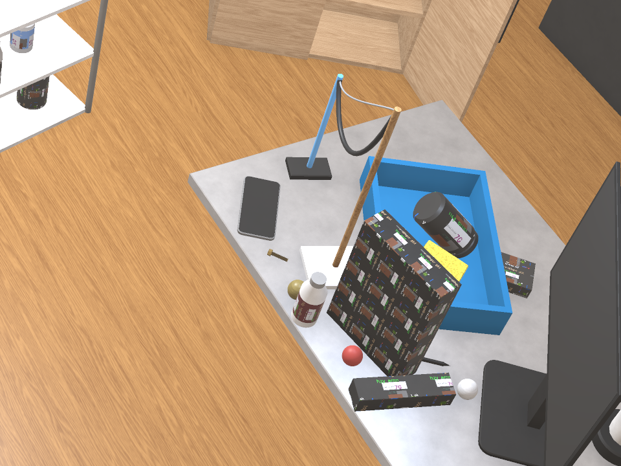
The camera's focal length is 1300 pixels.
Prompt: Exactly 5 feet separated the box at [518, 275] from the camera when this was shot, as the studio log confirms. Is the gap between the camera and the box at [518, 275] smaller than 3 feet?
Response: no

